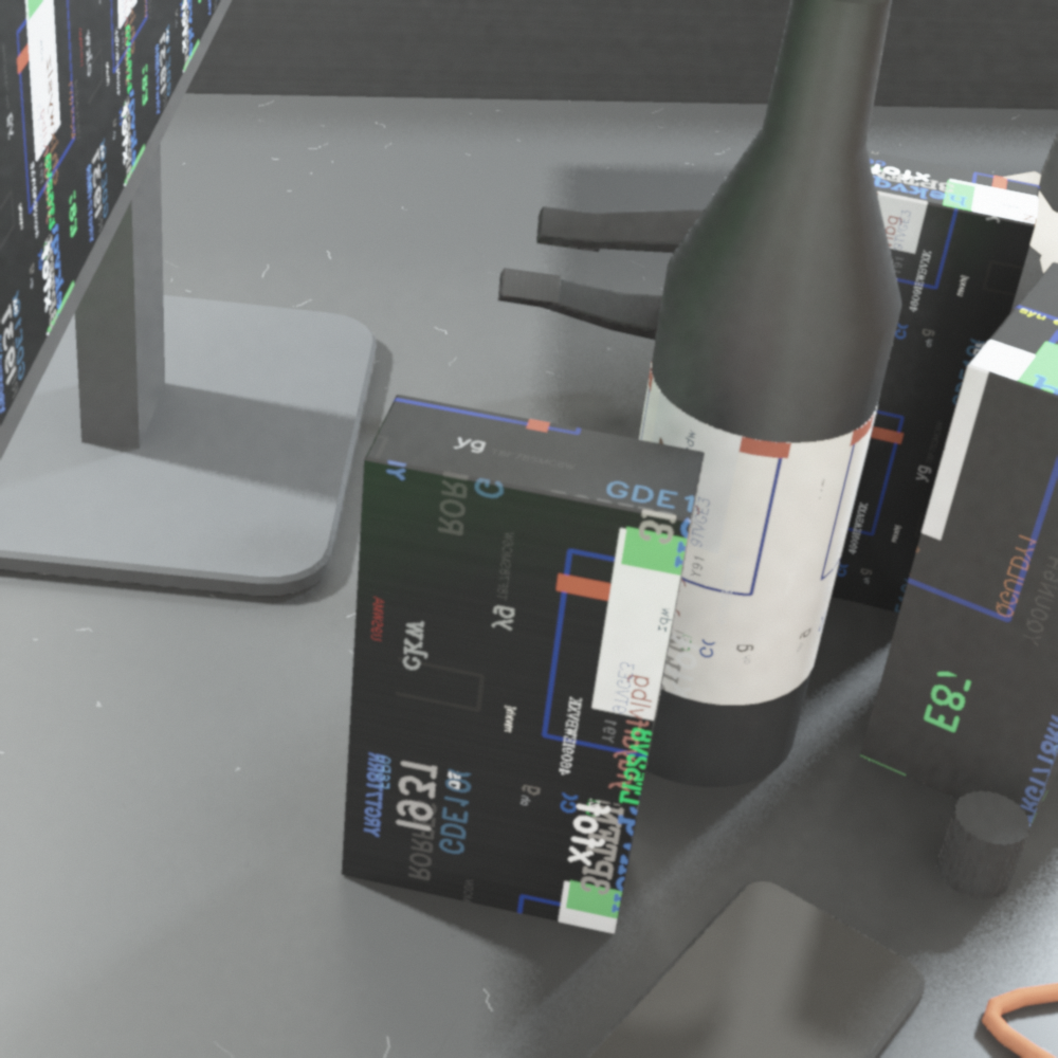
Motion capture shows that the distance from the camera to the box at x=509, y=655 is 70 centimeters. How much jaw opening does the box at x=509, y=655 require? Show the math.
Depth = 70.0 cm (given)
Endpoints: (354, 635), (659, 692)
Span in the image = sqrt((659 - 354)**2 + (692 - 635)**2) = 310 px
Focal length ~ 1820 px
Real span = depth * span in the image / focal length = 70.0 * 310 / 1820 = 11.9 cm
